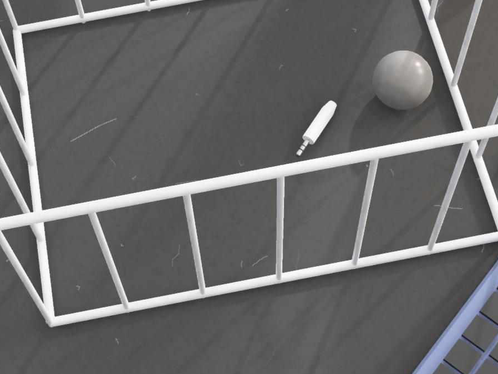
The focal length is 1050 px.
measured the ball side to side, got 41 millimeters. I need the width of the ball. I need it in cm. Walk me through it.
Actual size ≈ 4.1 cm (given)
Answer: 4.1 cm
